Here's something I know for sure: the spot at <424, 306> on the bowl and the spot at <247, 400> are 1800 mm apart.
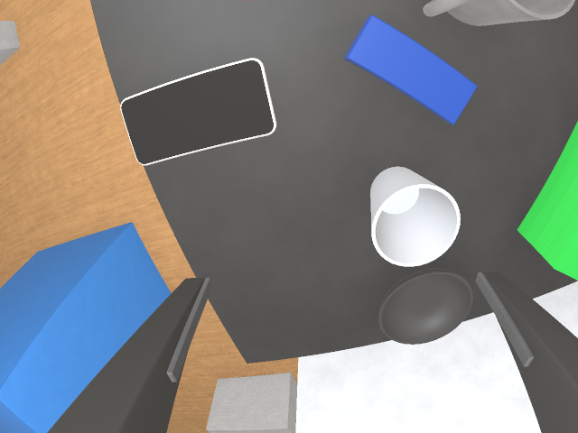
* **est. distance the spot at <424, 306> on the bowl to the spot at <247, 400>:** 1800 mm
